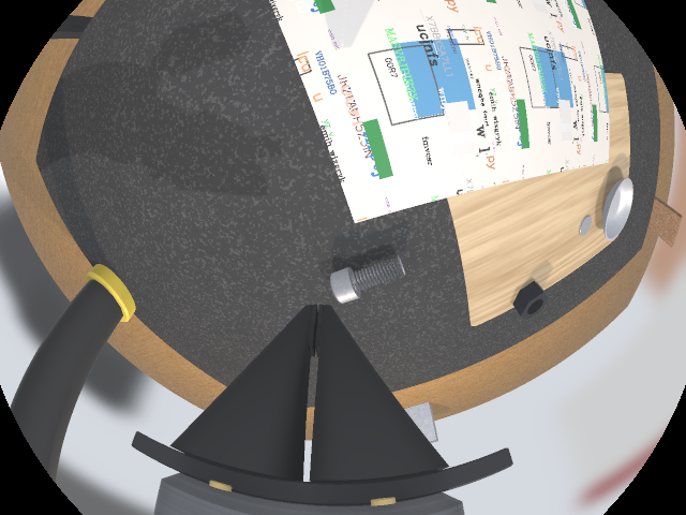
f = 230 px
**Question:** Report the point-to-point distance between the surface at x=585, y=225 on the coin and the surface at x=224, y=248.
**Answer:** About 37.2 centimeters, straight-line.

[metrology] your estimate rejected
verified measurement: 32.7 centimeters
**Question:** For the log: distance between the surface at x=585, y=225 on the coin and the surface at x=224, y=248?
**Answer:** No need to estimate: it's 32.7 centimeters.

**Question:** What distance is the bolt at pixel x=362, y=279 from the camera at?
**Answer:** 14.3 centimeters from the camera.

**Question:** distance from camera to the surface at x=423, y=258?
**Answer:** 15.3 centimeters.

